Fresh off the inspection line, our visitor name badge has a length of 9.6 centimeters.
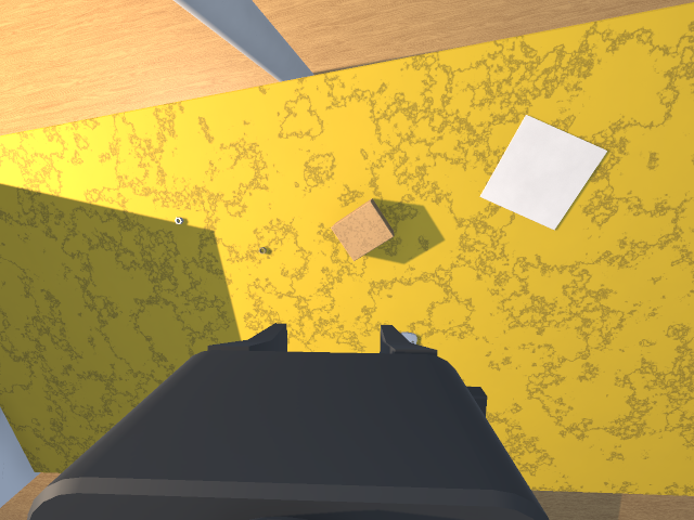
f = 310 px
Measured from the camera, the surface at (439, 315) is 45.1 centimeters away.
